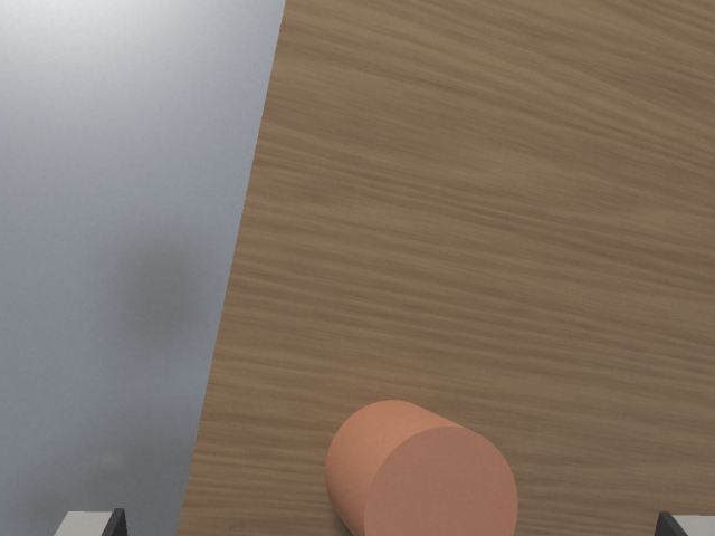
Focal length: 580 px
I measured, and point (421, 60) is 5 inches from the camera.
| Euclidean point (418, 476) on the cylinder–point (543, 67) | 4 inches. |
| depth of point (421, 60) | 5 inches. |
